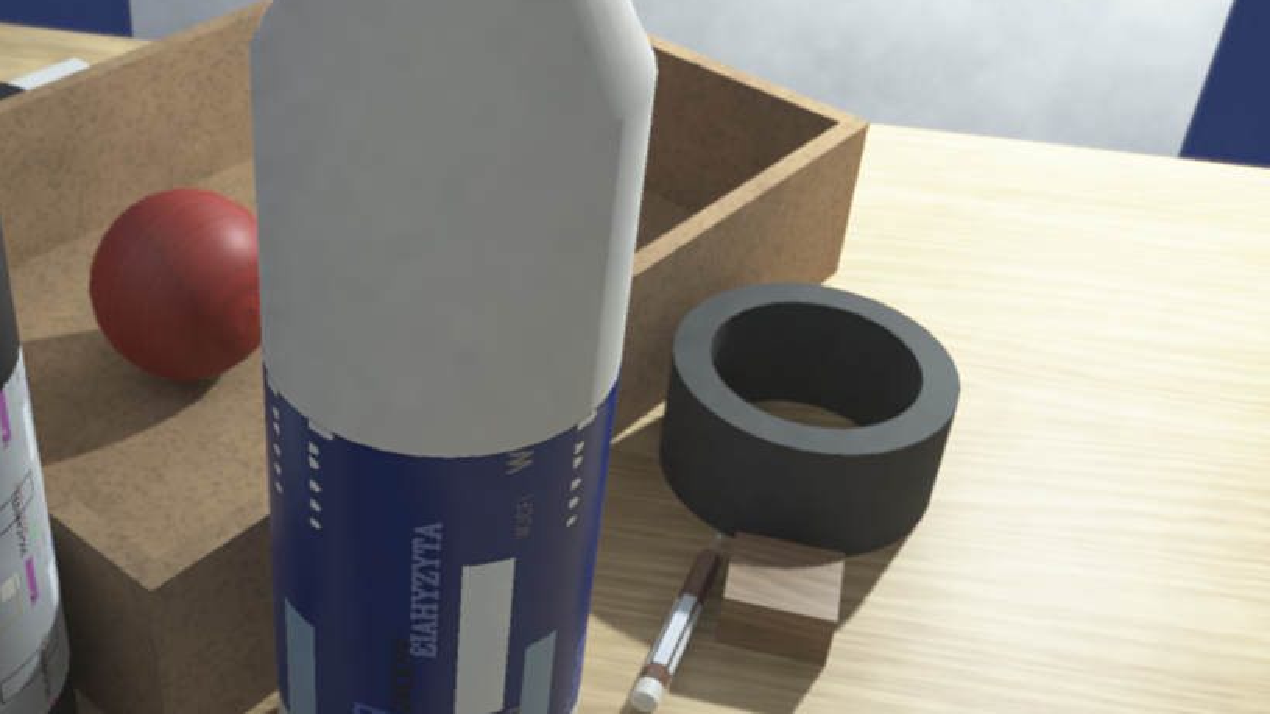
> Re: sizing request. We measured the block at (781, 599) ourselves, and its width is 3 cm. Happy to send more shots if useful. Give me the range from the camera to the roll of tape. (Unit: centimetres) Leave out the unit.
50.8
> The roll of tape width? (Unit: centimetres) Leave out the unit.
8
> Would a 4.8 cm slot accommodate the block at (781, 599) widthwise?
Yes
